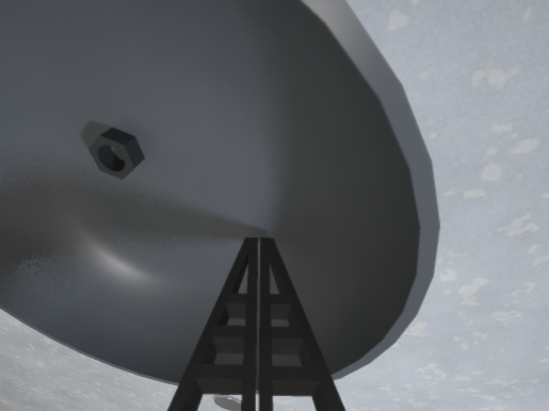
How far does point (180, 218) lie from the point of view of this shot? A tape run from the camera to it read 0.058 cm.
I think there's been a mix-up: it looks like 10.4 cm, not 0.058 cm.
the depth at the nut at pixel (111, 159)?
Close to 9 cm.
